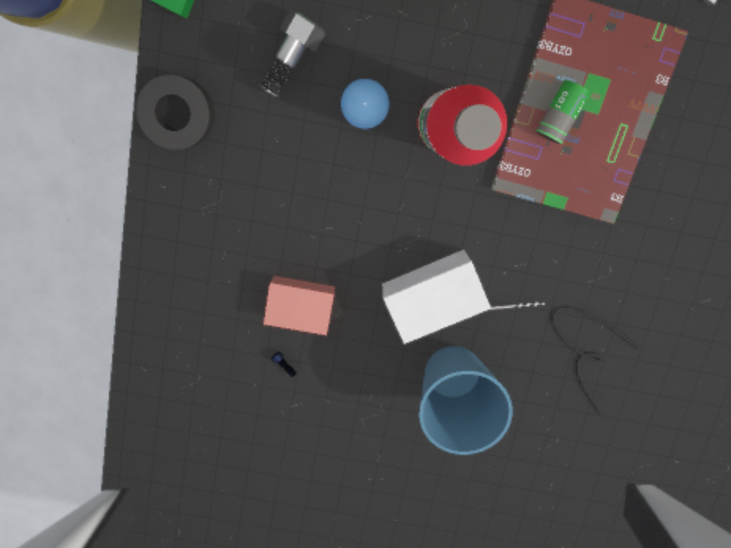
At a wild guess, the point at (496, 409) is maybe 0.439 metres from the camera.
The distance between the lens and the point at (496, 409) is 0.549 metres.
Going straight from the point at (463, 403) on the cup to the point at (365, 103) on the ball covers 0.315 metres.
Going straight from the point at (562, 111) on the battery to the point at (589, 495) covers 0.422 metres.
